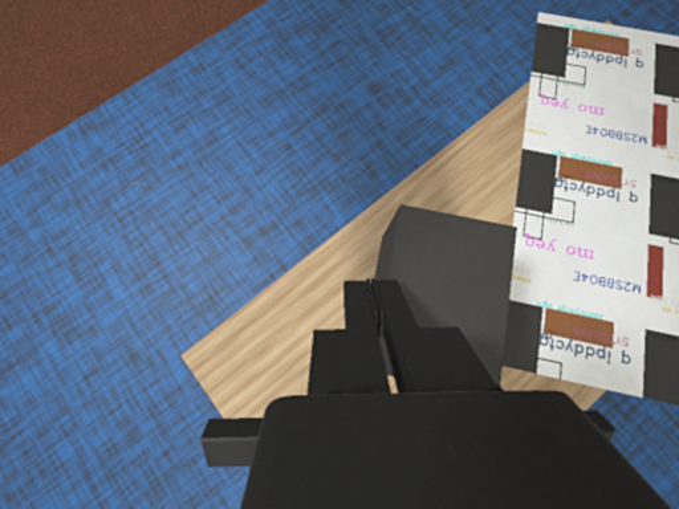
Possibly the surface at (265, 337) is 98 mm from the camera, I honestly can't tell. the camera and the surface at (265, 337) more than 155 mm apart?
Yes.
